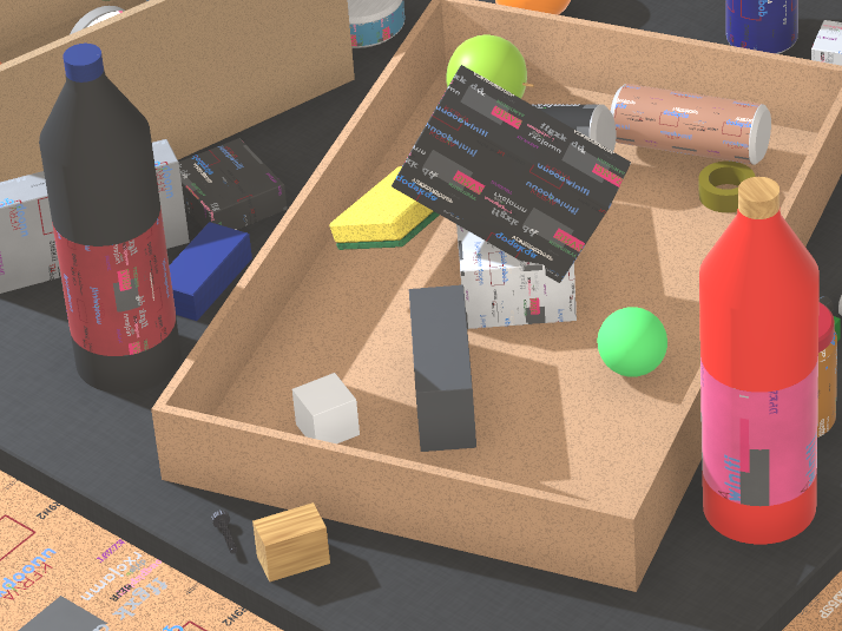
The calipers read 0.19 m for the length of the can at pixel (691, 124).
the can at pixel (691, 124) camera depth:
3.98 m
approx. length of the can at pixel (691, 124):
0.19 m
